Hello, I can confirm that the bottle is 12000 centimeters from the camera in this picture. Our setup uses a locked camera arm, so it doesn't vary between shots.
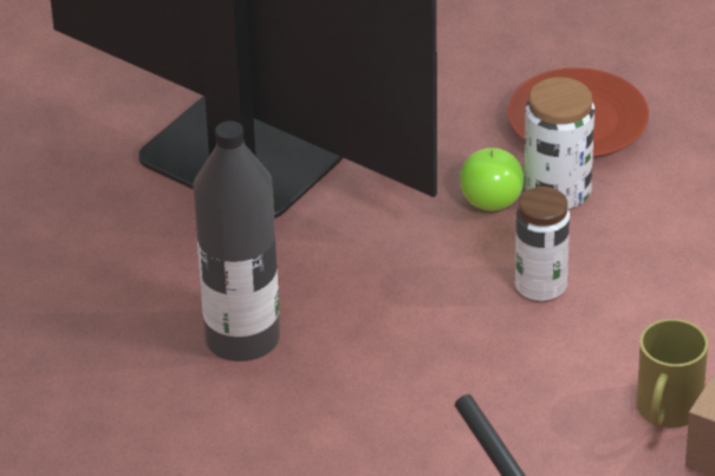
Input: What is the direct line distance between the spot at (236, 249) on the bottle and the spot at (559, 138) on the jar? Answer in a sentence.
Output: My estimate is 45 centimeters.
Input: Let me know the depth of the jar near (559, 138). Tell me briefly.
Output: Depth: 329 centimeters.
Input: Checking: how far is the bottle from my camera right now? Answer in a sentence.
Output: 12000 centimeters can't be right. It looks like about 304 centimeters.
